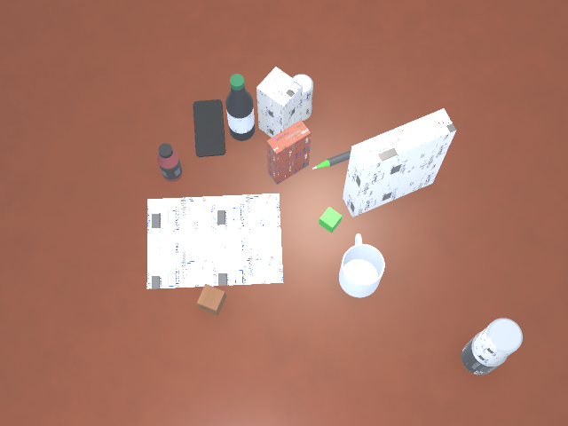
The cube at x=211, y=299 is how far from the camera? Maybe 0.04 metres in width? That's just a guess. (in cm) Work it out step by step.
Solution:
Real size ≈ 5.1 cm
Opposite edges: (200, 294), (222, 304)
Size in pixels = √((222 − 200)² + (304 − 294)²) = 24 px
Focal length ≈ 830 px
Distance from the camera = focal length × real size / size in pixels = 830 × 5.1 / 24 = 176.4 cm
